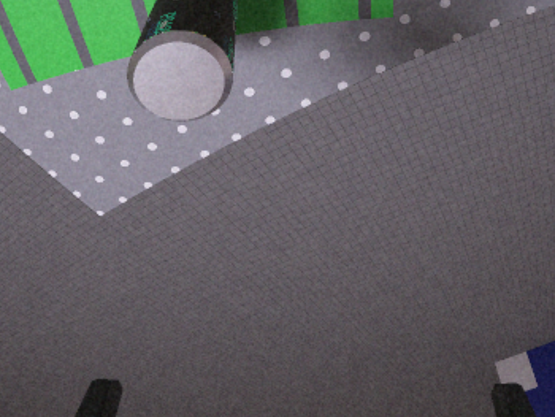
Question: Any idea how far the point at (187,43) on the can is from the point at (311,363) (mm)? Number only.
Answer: 2179

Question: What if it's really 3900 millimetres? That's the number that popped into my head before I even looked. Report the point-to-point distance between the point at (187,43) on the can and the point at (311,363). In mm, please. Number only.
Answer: 2179

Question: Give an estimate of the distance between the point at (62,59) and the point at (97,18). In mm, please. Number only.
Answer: 48

